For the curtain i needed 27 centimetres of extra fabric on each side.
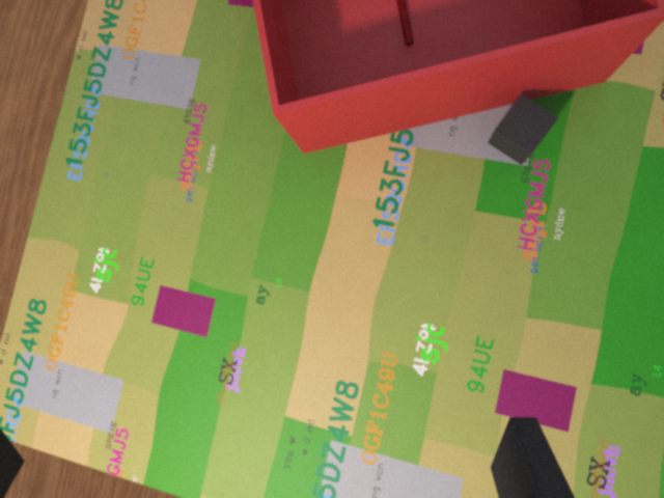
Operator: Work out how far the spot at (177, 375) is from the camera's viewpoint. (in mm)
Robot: 334
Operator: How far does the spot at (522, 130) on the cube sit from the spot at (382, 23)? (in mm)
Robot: 127
